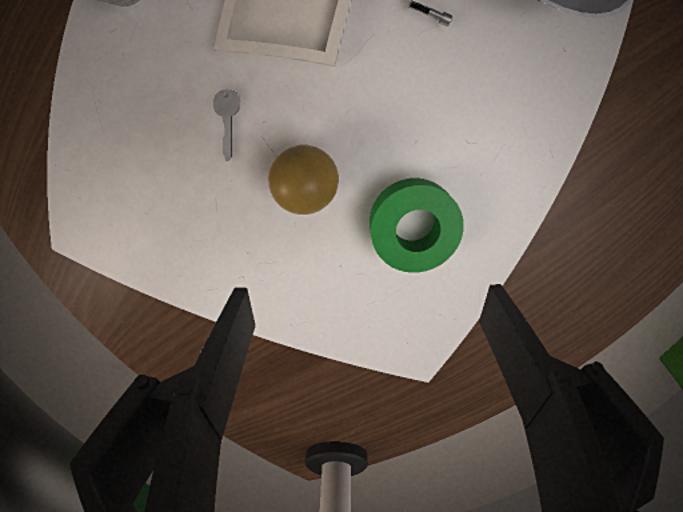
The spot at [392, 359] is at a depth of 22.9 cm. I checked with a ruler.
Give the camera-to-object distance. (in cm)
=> 22.9 cm
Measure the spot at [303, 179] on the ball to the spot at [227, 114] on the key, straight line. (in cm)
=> approximately 6.1 cm
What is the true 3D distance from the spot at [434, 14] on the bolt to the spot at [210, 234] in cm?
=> approximately 17.4 cm
